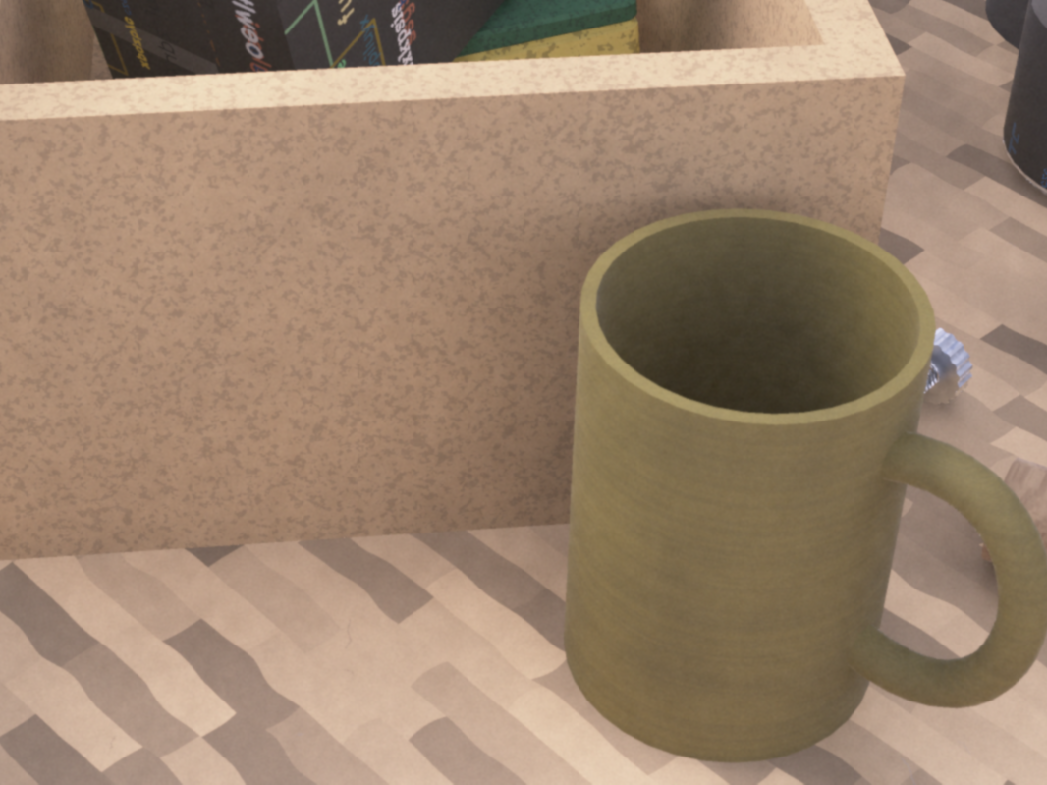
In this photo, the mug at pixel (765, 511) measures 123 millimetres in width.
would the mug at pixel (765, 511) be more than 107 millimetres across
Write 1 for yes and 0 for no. 1
